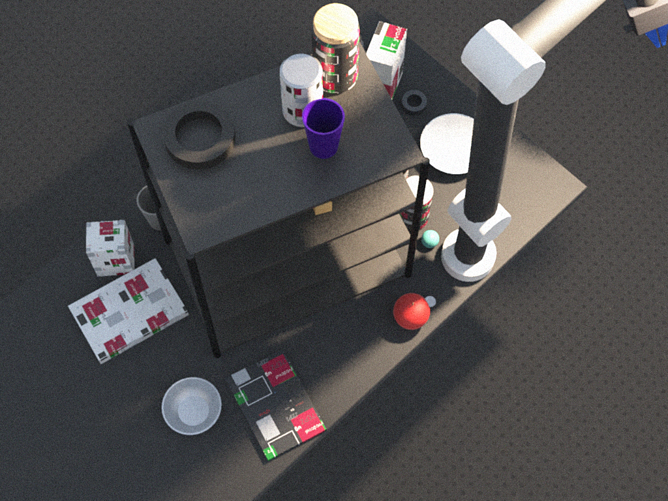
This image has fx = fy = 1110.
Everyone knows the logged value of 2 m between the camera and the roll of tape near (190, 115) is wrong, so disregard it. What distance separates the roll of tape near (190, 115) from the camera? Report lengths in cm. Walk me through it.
Actual size ~ 11.4 cm
Edge pixels: (164, 140), (234, 130)
Apparent size = sqrt((234 - 164)**2 + (140 - 130)**2) = 71 px
Depth = focal length * actual size / apparent size = 1110 * 11.4 / 71 = 178.2 cm
